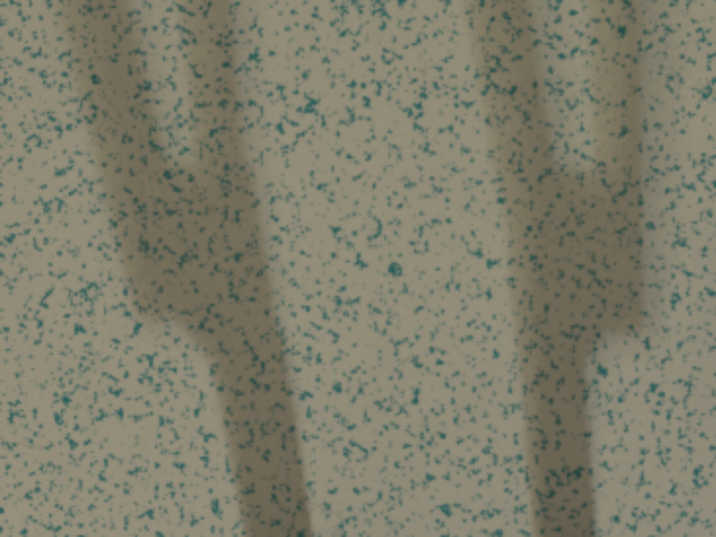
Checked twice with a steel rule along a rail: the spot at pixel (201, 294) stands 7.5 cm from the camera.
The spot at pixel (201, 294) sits 7.5 cm from the camera.
